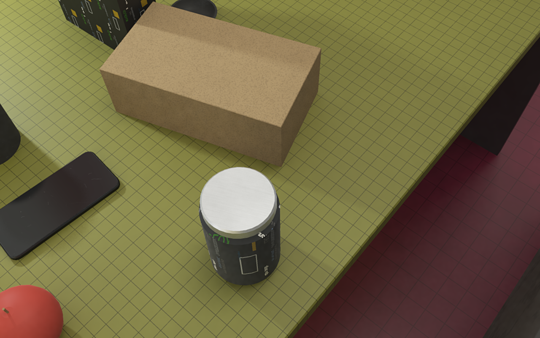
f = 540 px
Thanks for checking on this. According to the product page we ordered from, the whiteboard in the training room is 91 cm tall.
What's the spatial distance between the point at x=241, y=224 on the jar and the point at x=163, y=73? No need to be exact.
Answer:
27 cm
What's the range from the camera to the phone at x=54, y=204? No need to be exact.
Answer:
69 cm
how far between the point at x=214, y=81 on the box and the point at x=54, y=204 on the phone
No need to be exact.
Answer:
26 cm
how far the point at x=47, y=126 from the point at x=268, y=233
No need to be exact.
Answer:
40 cm
